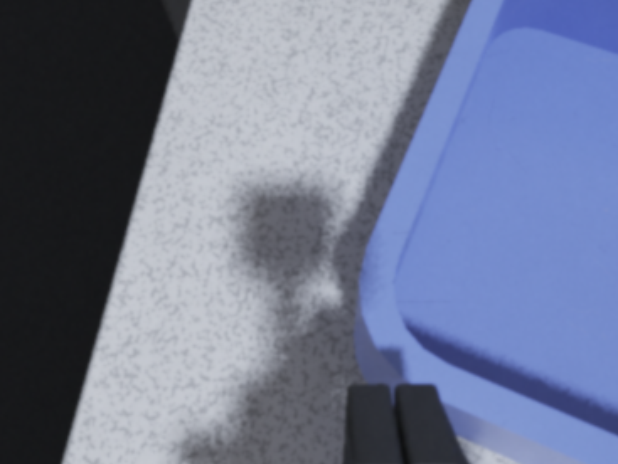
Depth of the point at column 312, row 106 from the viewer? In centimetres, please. 24.2
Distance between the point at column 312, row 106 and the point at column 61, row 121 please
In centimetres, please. 55.4
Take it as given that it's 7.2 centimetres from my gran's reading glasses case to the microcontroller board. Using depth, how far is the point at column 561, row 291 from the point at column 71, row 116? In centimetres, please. 66.4
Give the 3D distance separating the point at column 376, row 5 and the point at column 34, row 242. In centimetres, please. 56.2
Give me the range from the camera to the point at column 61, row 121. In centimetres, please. 70.2
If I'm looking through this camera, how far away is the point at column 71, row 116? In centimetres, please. 72.3
